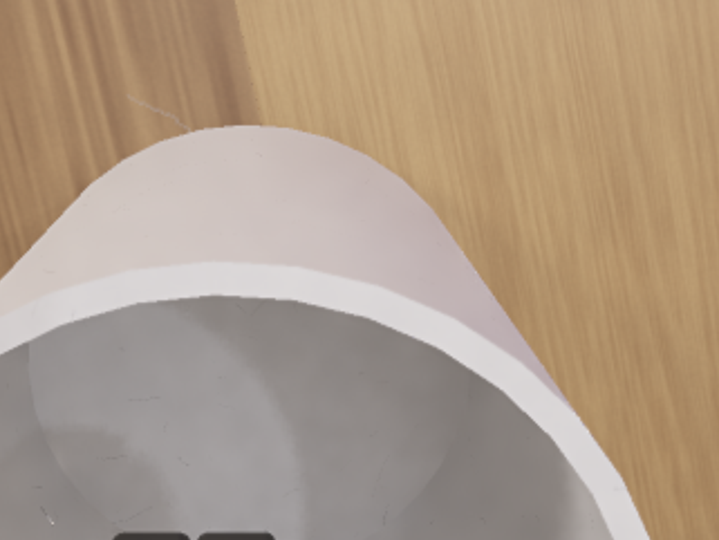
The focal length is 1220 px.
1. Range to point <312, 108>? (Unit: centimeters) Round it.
21
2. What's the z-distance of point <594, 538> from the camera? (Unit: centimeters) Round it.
13
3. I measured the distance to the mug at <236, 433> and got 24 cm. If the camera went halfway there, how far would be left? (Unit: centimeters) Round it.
12
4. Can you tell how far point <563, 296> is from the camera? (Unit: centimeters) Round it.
24
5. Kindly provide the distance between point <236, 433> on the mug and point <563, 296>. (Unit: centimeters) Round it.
7
